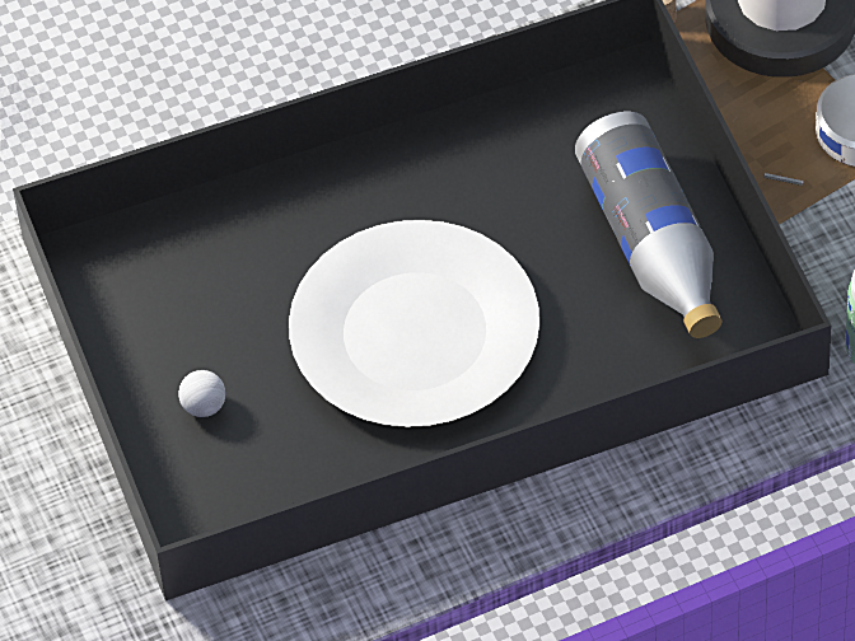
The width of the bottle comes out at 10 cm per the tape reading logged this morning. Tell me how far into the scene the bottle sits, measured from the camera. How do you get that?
Physical size = 10.0 cm (as stated)
Edge pixels: (620, 244), (691, 208)
Size in the image = sqrt((691 - 620)^2 + (244 - 208)^2) = 80 px
Focal length: about 4480 px
Distance = focal length * physical size / size in the image = 4480 * 10.0 / 80 = 560.0 cm
